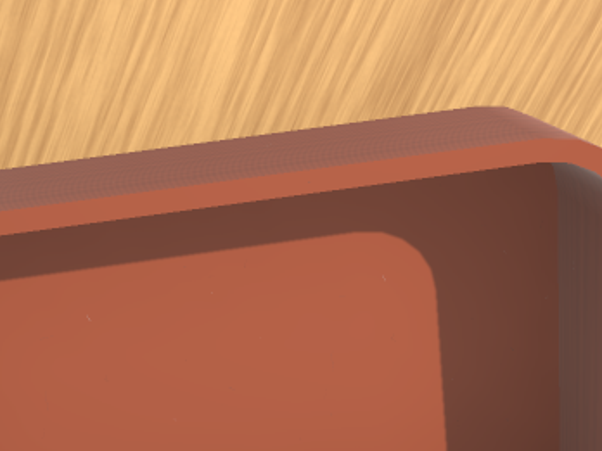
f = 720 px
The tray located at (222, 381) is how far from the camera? Roughly 14.9 cm from the viewpoint.
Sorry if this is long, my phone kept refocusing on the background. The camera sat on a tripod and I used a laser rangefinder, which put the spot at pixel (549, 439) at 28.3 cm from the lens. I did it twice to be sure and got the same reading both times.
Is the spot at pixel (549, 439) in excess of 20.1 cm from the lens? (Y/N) Y.
